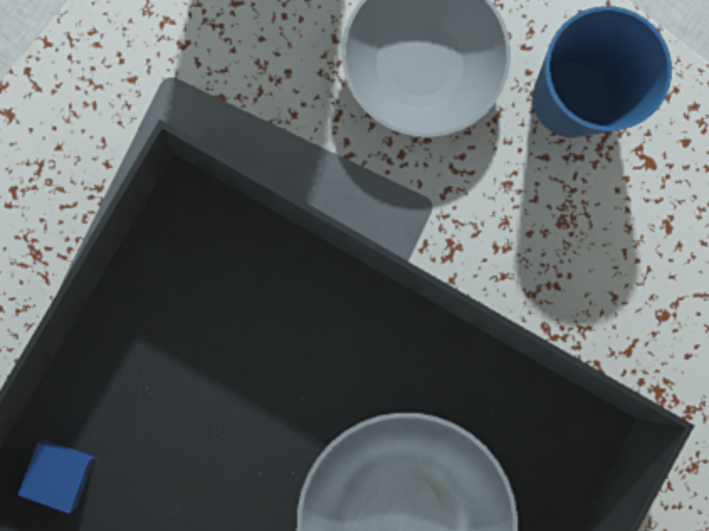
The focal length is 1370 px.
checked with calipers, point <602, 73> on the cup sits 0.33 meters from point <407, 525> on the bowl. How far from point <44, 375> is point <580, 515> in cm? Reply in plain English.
In the real scene, point <580, 515> and point <44, 375> are separated by 36.7 cm, point to point.
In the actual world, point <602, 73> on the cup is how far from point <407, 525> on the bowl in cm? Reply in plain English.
In the real scene, point <602, 73> on the cup and point <407, 525> on the bowl are separated by 33 cm, point to point.
